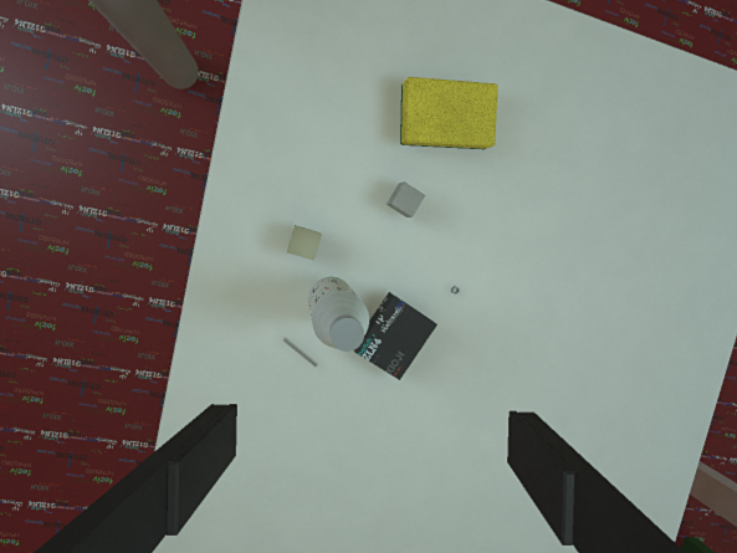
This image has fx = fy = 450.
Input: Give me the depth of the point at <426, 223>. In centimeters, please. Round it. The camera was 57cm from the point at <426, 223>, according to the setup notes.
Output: 57cm
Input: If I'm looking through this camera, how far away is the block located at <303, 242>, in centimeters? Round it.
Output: 52cm
